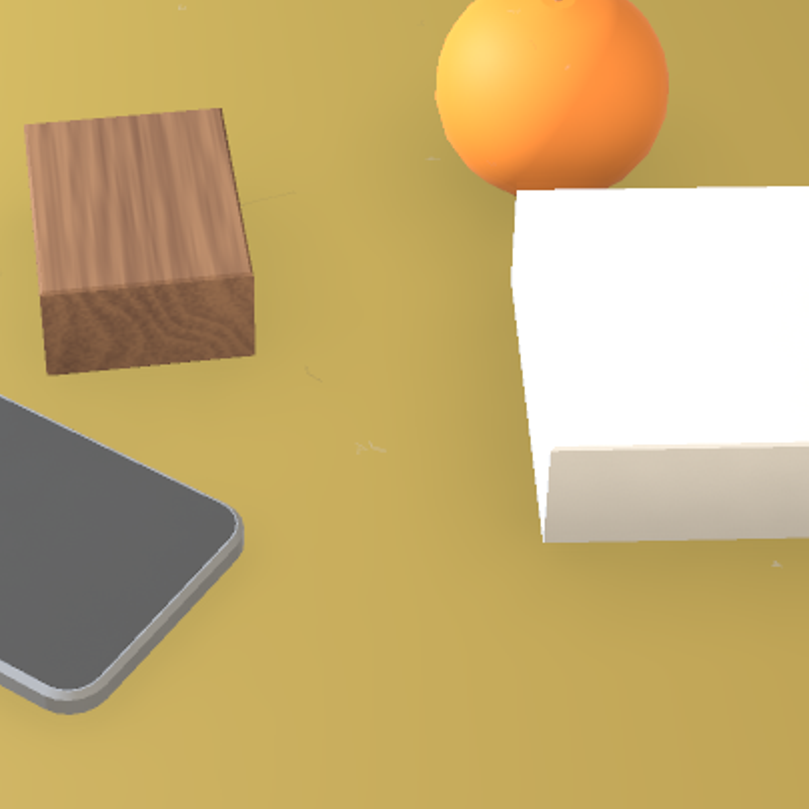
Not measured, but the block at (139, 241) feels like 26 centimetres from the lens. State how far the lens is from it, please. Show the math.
Real span ≈ 5.5 cm
Opposite edges: (37, 250), (242, 231)
Span in the image = √((242 - 37)² + (250 - 231)²) = 206 px
Focal length ≈ 2600 px
Depth = focal length · real span / span in the image = 2600 · 5.5 / 206 = 69.4 cm
